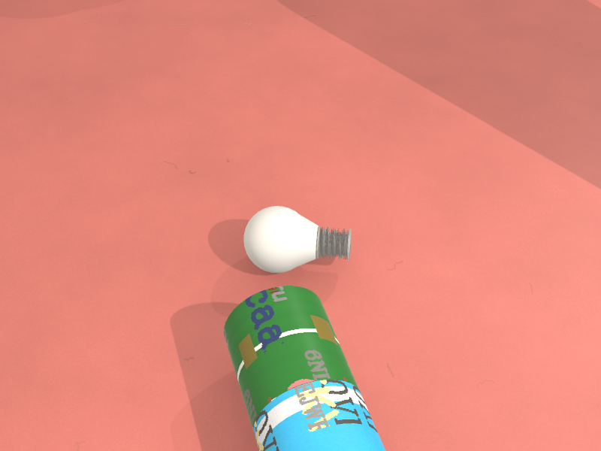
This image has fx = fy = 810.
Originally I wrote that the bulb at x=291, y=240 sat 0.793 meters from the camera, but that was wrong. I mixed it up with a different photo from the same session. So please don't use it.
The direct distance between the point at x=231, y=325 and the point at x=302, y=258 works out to 0.047 meters.
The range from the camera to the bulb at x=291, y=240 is 0.281 meters.
